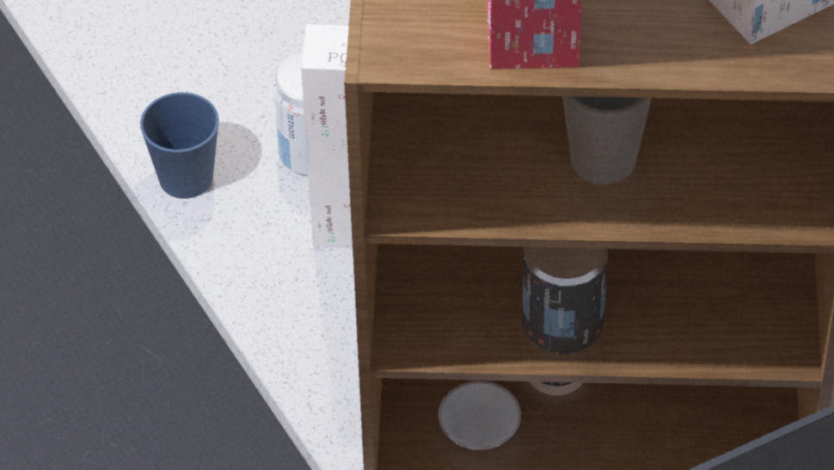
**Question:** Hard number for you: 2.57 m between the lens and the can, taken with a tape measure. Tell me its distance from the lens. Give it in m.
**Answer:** 2.57 m

